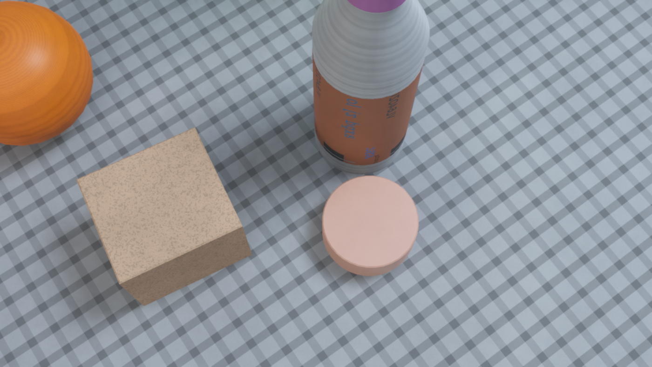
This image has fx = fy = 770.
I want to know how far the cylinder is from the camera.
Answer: 16.5 in from the camera.
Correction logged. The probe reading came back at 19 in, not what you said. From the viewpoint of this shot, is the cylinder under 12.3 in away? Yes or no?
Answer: no
